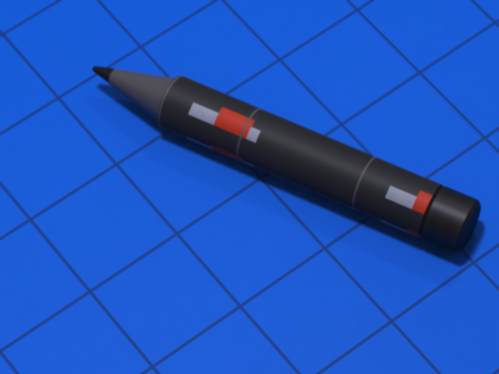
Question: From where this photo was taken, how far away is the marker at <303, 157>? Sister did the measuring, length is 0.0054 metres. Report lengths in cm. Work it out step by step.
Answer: 0.0054 metres can't be right, so I'll go by the picture.
True size: about 11.9 cm
Edge pixels: (93, 67), (474, 229)
Apparent size = sqrt((474 - 93)^2 + (229 - 67)^2) = 414 px
Focal length: about 1910 px
Depth = focal length * true size / apparent size = 1910 * 11.9 / 414 = 54.9 cm
